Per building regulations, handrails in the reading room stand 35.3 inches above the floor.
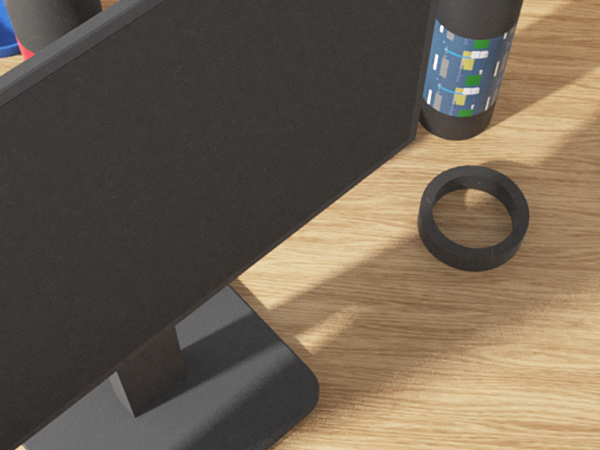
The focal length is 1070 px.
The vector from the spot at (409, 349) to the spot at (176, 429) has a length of 8.2 inches.
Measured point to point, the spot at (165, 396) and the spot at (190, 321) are 2.8 inches apart.
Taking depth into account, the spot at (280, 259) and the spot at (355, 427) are 6.7 inches apart.
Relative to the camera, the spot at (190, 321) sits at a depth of 36.3 inches.
